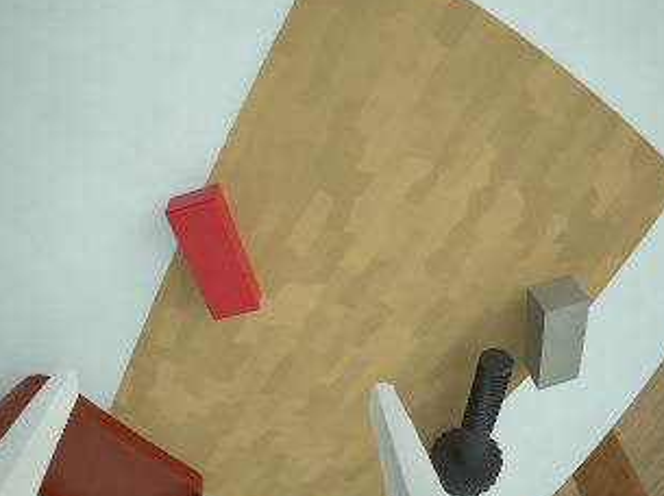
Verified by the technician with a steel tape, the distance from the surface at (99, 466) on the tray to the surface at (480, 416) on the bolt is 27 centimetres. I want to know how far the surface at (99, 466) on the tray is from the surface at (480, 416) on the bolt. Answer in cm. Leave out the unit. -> 27
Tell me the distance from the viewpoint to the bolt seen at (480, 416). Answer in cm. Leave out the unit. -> 28.1
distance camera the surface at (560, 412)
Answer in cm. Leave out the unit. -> 34.6
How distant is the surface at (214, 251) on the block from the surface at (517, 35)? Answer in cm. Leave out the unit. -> 16.9
